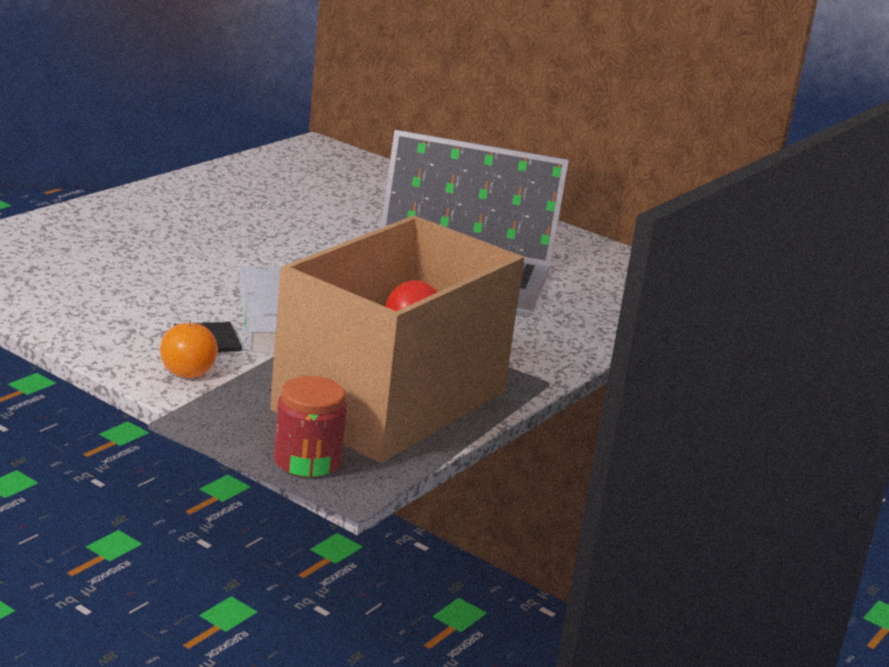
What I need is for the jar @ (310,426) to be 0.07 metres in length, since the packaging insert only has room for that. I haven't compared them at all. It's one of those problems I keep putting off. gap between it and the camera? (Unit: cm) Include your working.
Actual size ≈ 13.3 cm
Endpoints: (306, 477), (314, 376)
Apparent size = √((314 - 306)² + (477 - 376)²) = 101 px
Focal length ≈ 1510 px
Distance = focal length · actual size / apparent size = 1510 · 13.3 / 101 = 198.8 cm
